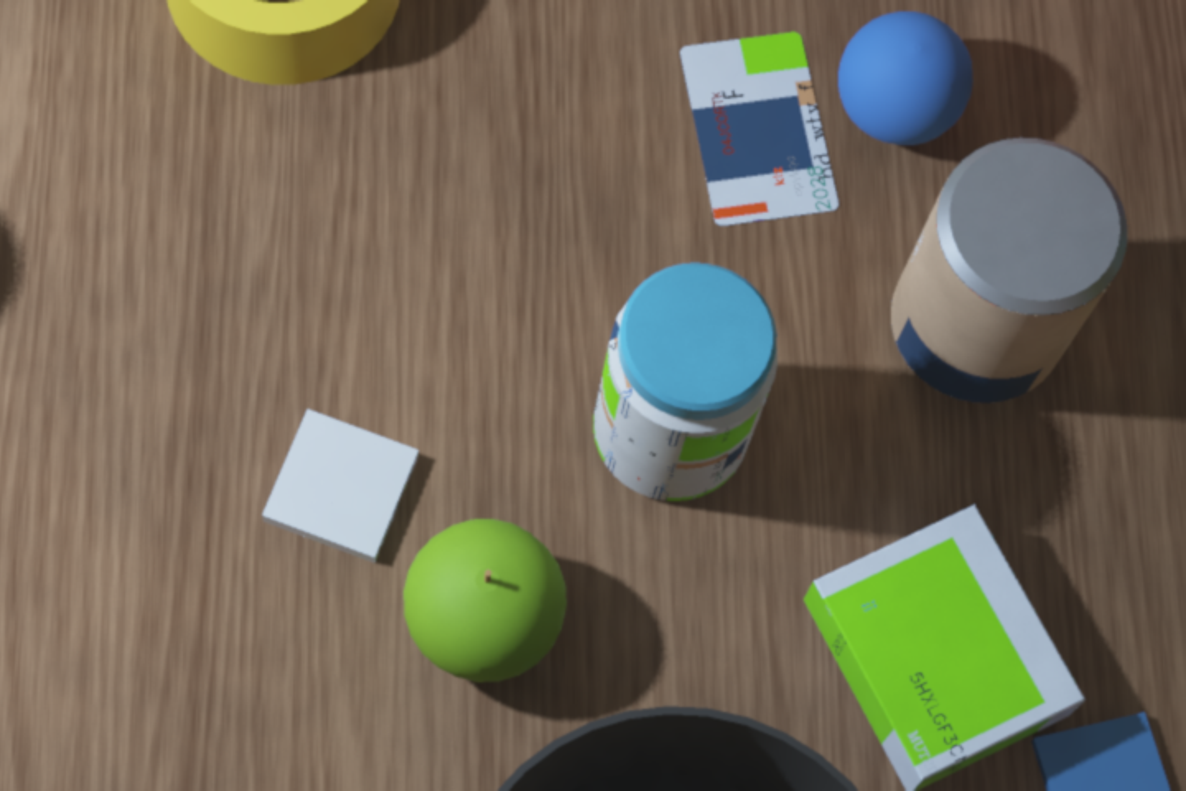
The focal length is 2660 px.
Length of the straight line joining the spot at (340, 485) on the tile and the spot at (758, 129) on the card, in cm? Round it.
Approx. 24 cm
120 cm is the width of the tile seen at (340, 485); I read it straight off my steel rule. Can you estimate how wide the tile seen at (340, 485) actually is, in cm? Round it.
120 cm can't be right. It looks like about 5 cm.
